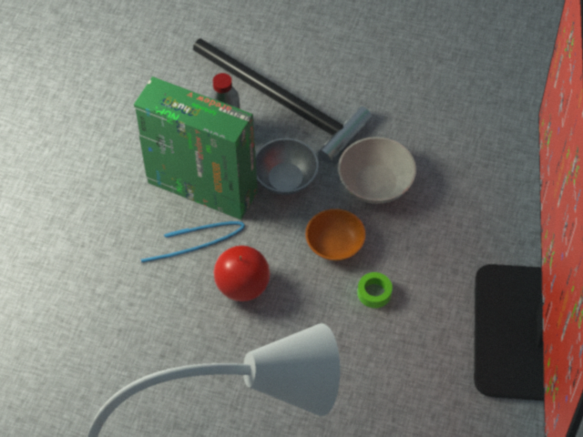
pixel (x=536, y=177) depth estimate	2.21 m
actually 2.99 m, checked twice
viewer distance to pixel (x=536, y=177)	2.99 m
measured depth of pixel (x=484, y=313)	2.8 m
